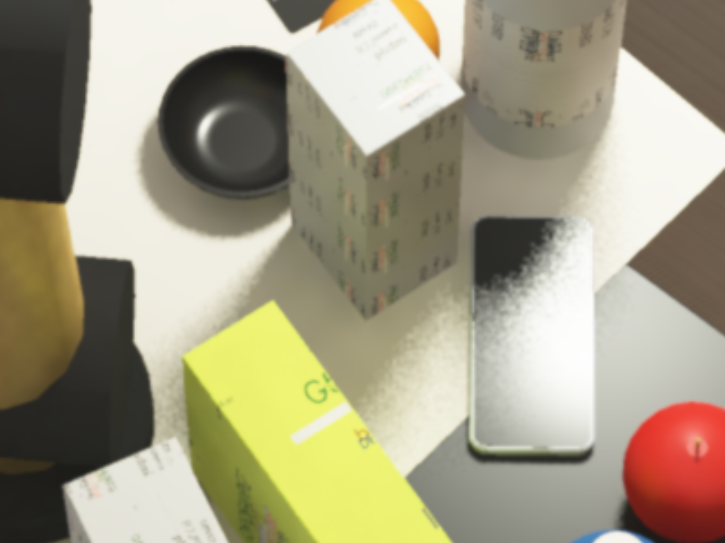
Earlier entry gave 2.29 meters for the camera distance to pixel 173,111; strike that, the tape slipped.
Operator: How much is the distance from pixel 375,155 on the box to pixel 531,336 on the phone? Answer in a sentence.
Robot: From pixel 375,155 on the box to pixel 531,336 on the phone it is 0.21 meters.
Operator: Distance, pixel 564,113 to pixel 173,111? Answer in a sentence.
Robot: Going straight from pixel 564,113 to pixel 173,111 covers 0.22 meters.
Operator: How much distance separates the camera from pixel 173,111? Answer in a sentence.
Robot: The camera depth at pixel 173,111 is 2.57 meters.
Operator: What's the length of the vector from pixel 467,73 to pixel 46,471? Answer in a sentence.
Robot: Pixel 467,73 and pixel 46,471 are 0.33 meters apart.
